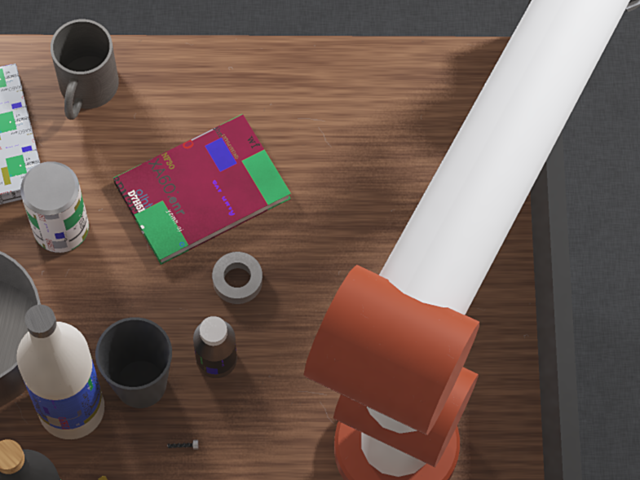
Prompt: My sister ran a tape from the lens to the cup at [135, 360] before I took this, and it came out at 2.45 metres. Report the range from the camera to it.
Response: 2.45 metres

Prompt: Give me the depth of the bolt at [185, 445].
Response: Approx. 2.41 metres

